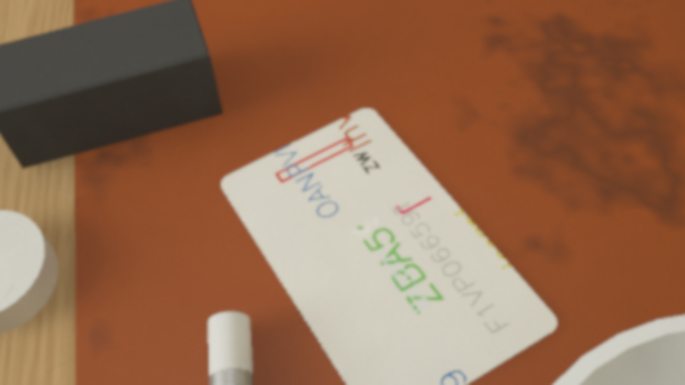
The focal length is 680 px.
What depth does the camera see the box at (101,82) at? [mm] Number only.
186
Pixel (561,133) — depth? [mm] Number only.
210
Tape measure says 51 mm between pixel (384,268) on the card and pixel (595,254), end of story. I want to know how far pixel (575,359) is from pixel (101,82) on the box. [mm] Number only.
132
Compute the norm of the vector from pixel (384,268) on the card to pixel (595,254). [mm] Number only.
51
